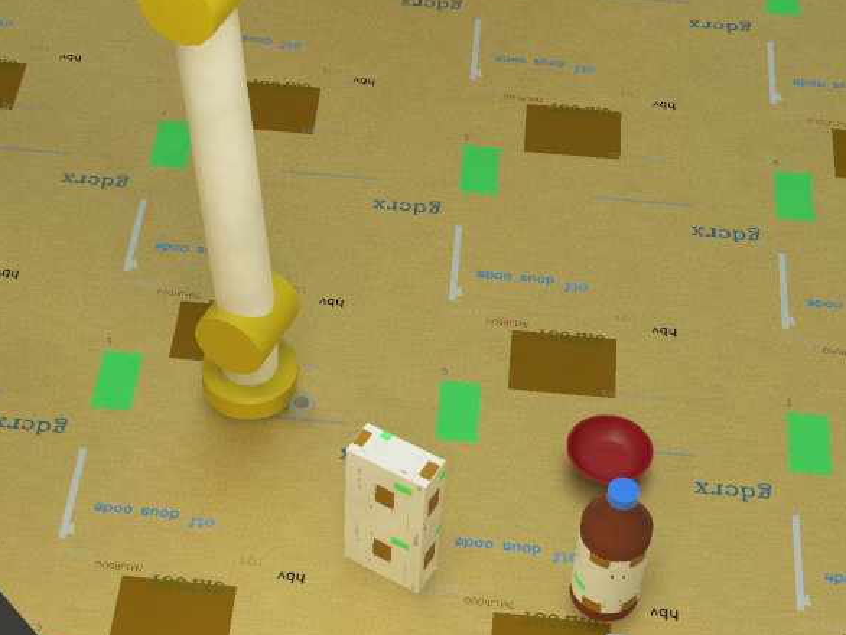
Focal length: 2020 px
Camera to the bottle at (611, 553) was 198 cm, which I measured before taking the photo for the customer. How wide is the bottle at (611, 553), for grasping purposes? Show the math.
Distance from the camera = 198.0 cm (as stated)
Opposite edges: (578, 542), (646, 556)
Size in pixels = √((646 − 578)² + (556 − 542)²) = 69 px
True size = distance from the camera × size in pixels / focal length = 198.0 × 69 / 2020 = 6.8 cm
